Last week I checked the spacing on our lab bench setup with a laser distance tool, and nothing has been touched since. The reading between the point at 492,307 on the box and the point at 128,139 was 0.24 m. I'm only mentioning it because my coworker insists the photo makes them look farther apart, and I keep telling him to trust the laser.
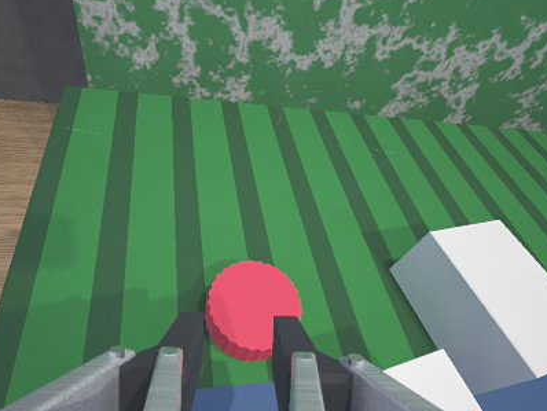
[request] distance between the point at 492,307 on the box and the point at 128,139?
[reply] 0.24 m
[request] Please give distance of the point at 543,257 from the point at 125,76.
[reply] 0.438 m
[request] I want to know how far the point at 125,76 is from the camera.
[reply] 0.385 m
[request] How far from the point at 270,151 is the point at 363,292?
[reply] 0.127 m
